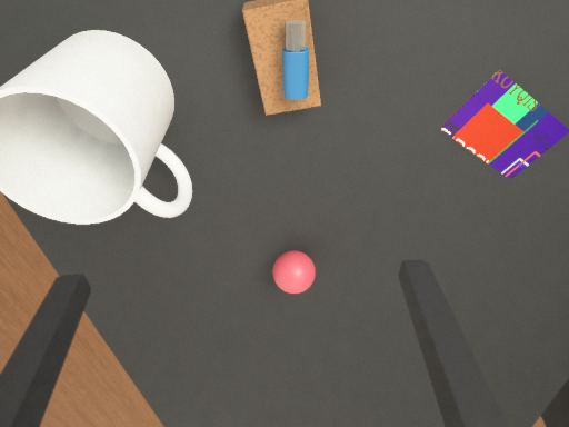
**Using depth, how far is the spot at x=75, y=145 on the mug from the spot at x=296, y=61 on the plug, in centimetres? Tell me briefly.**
It's about 16.6 cm.

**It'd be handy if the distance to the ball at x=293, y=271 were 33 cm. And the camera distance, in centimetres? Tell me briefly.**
I'd say 35 cm.

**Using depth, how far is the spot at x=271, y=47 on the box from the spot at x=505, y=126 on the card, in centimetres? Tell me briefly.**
My estimate is 18.8 cm.

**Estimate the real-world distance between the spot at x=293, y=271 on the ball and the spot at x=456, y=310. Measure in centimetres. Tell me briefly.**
Roughly 21.8 cm in a straight line.

